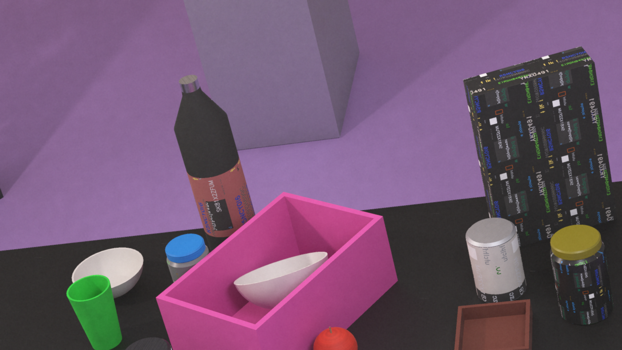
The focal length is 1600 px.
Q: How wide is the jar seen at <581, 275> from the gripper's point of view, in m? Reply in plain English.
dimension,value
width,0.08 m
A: From what you told me, 0.08 m.
